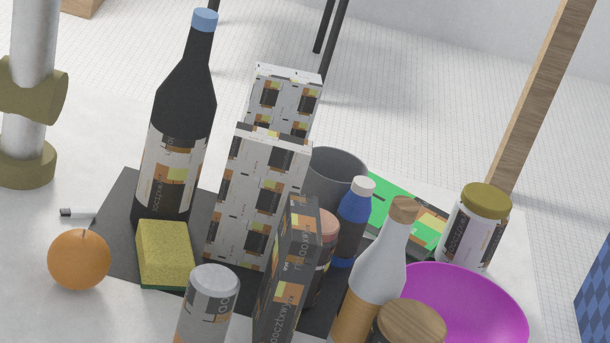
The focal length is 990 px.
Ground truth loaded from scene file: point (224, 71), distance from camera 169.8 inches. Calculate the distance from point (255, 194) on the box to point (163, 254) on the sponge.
7 inches
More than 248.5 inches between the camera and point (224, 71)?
No
